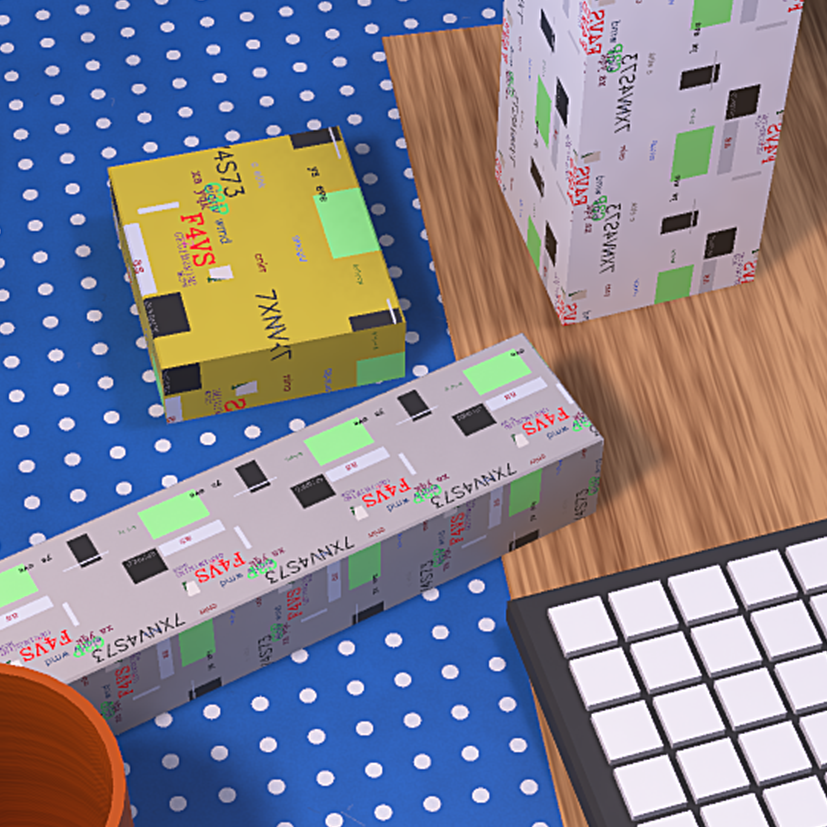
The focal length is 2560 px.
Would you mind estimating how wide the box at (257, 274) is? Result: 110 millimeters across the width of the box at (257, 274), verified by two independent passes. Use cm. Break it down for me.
Physical span: about 11.0 cm (given)
No estimate is needed, so the answer is 11.0 cm.
